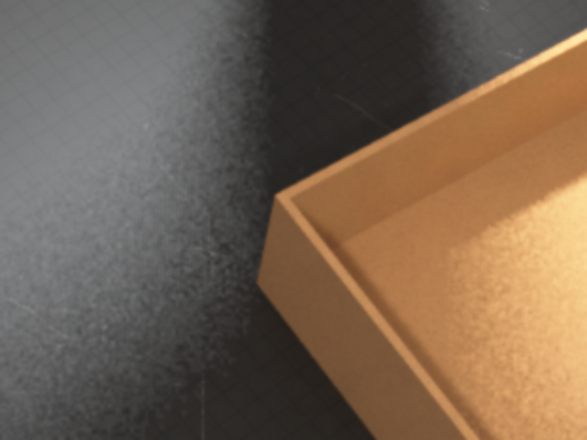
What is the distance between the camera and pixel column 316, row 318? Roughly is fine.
40 inches.
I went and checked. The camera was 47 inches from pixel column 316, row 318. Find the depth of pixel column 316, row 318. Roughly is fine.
47 inches.
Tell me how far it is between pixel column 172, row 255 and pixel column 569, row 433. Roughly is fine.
9 inches.
